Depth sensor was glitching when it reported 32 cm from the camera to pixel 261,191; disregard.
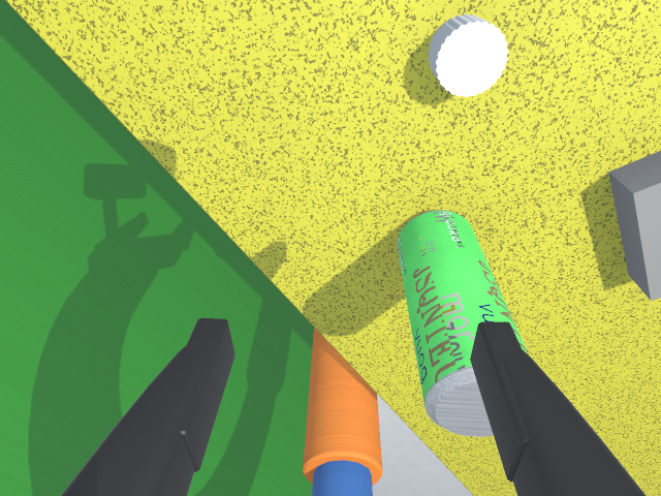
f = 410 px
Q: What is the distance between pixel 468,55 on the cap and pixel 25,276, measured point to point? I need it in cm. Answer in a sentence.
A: The straight-line distance between pixel 468,55 on the cap and pixel 25,276 is 53 centimetres.
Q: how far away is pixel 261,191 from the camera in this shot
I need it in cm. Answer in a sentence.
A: The camera is separated from pixel 261,191 by 27.5 centimetres.
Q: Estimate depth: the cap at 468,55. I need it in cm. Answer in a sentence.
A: In camera coordinates, the cap at 468,55 has a depth of 20 centimetres.
